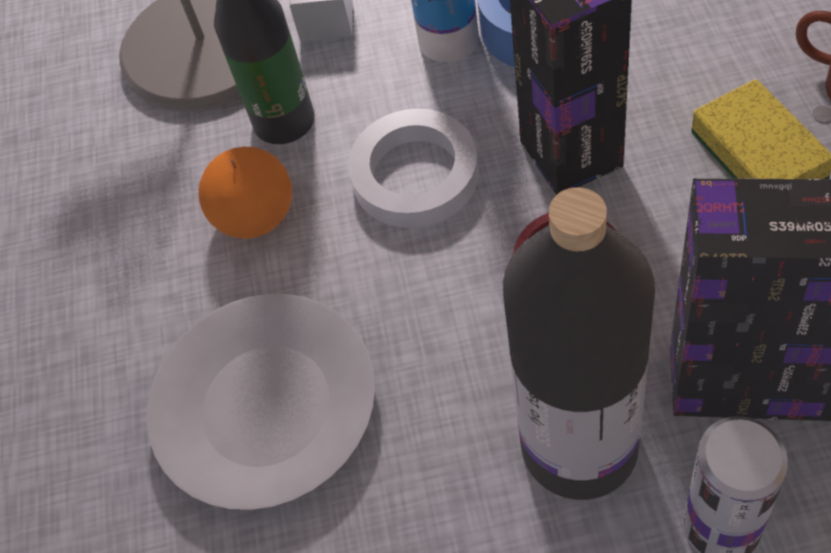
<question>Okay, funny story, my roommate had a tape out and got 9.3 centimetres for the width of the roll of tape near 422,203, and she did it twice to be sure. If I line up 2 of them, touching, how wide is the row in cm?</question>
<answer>That would be 18.6 centimetres.</answer>
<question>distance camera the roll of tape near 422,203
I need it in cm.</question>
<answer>Depth: 78.8 centimetres.</answer>
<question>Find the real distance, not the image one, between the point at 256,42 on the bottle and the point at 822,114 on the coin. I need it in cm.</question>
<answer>41.7 centimetres</answer>
